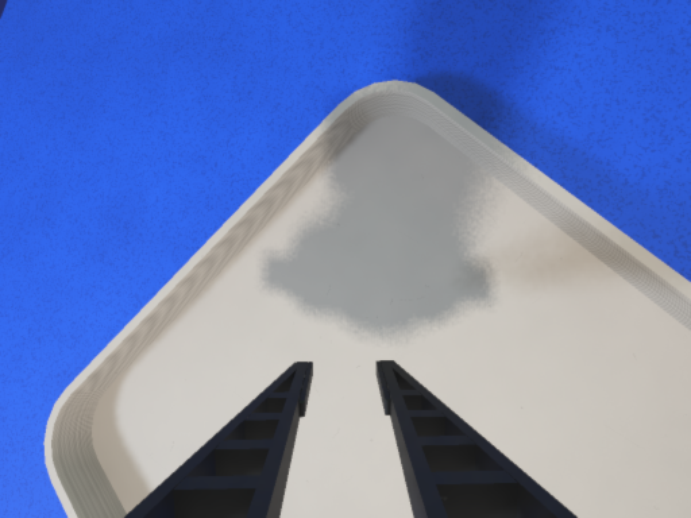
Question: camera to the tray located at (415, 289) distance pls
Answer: 18.4cm

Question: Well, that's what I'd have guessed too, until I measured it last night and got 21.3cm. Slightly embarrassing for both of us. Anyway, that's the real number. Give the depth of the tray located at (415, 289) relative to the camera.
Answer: 21.3cm

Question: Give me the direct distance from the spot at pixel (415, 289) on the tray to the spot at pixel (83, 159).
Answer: 30.1cm

